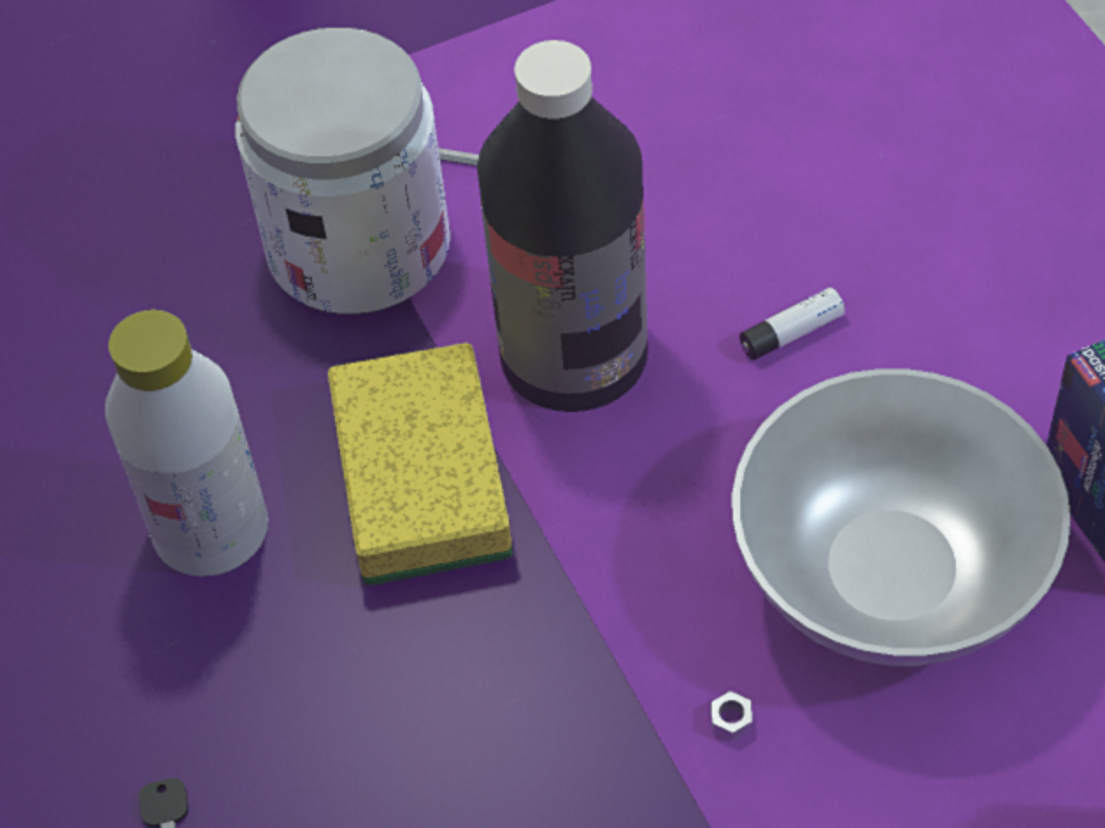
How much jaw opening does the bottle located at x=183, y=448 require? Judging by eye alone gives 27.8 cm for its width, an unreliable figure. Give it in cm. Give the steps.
Distance: about 89.4 cm
Endpoints: (122, 461), (238, 422)
Apparent size = sqrt((238 - 122)^2 + (461 - 422)^2) = 122 px
Focal length: about 2210 px
Physical size = distance * apparent size / focal length = 89.4 * 122 / 2210 = 4.9 cm
